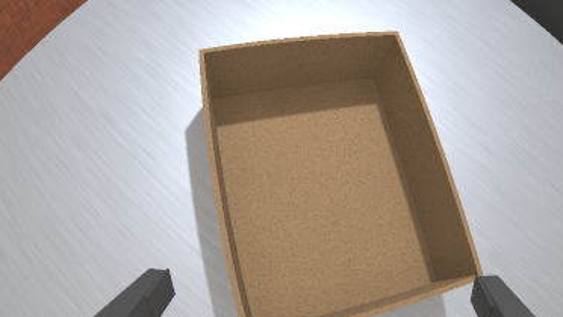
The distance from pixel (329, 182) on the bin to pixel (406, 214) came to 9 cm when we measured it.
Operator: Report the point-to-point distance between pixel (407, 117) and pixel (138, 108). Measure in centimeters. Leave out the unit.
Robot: 30.2
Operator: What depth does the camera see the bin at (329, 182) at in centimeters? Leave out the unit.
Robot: 38.3
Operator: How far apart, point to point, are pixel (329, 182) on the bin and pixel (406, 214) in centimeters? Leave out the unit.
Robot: 9
